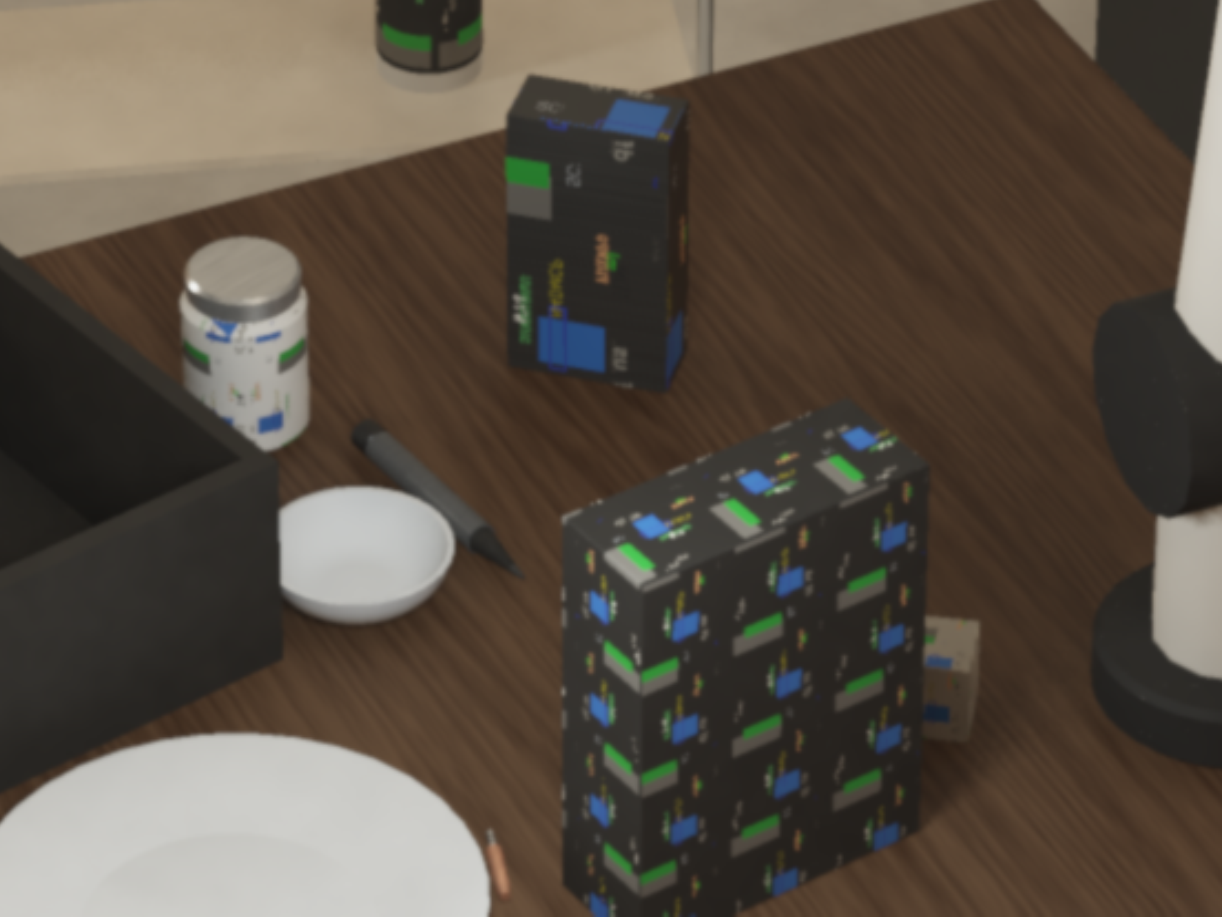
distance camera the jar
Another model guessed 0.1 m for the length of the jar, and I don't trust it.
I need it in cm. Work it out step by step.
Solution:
Actual span ≈ 9.9 cm
Edge pixels: (242, 237), (246, 435)
Span in the image = √((246 - 242)² + (435 - 237)²) = 198 px
Focal length ≈ 8060 px
Distance = focal length × actual span / span in the image = 8060 × 9.9 / 198 = 403.0 cm
